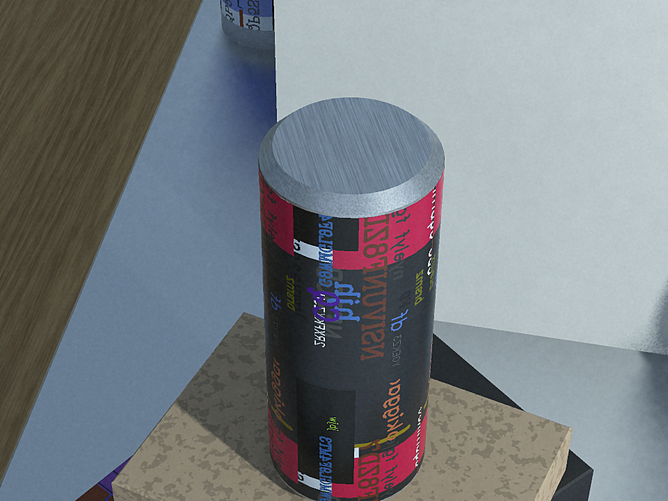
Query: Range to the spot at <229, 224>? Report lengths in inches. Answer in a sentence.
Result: The spot at <229, 224> sits about 33.3 inches away.
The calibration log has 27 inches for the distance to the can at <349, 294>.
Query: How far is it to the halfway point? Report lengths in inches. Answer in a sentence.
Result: Going by the figure you gave, it's 13.5 inches.
